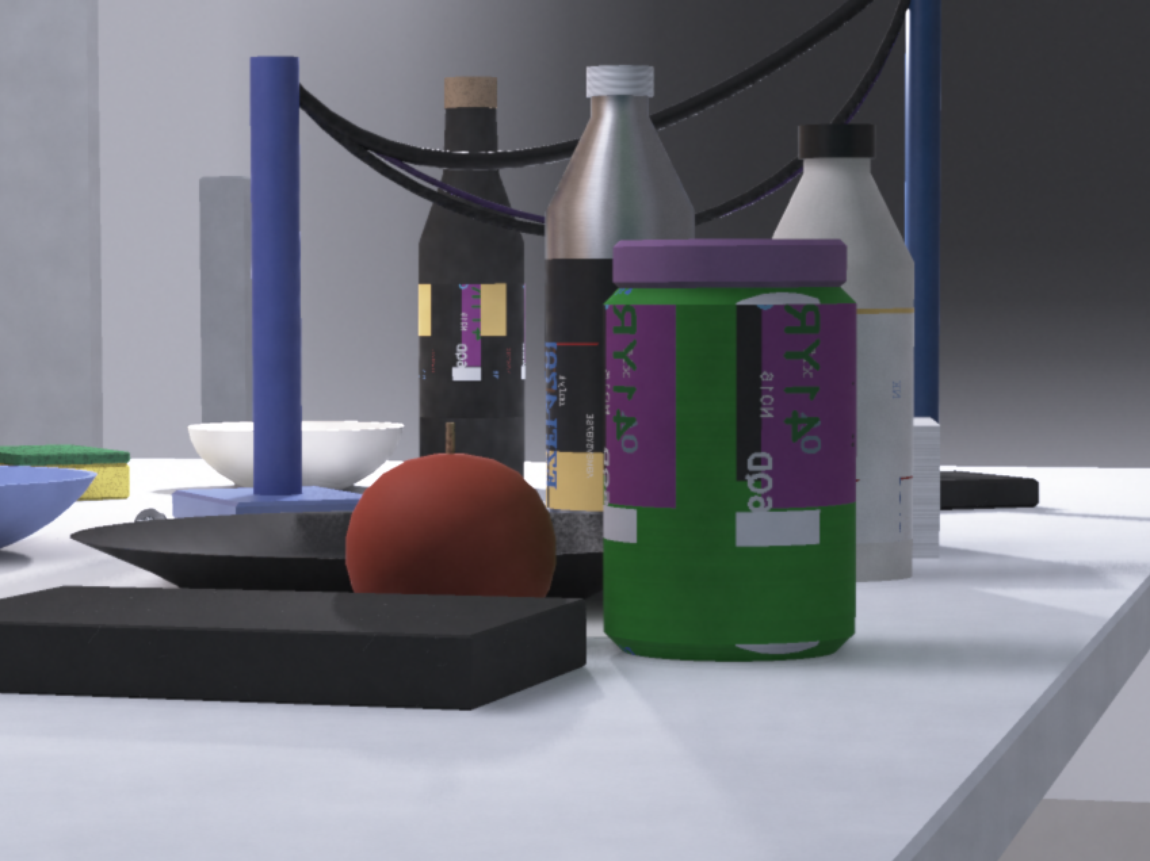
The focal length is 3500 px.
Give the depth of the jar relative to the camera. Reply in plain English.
I'd say 1068 millimetres.
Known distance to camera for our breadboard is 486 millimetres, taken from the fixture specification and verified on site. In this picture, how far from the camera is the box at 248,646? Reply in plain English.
Estimated at 984 millimetres.
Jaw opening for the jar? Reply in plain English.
That'd be about 78 millimetres.
